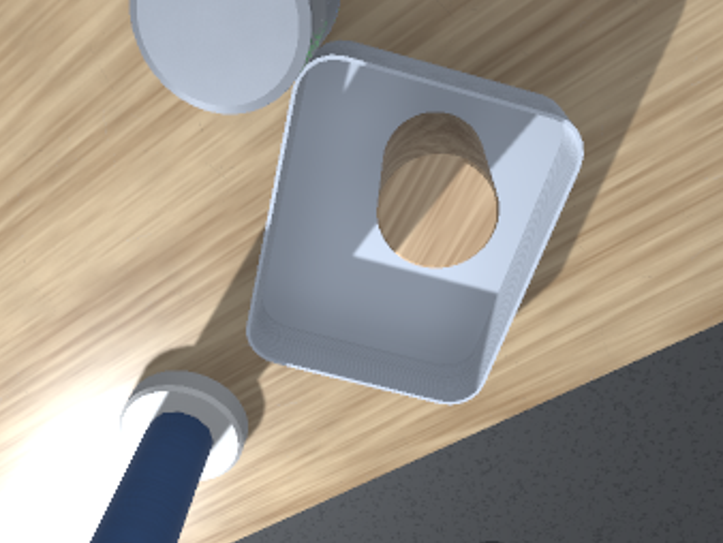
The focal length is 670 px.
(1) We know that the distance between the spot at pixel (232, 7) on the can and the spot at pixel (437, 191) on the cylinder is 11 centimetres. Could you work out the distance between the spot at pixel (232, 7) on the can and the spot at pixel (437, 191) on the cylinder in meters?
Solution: 0.11
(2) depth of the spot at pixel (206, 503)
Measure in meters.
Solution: 0.485
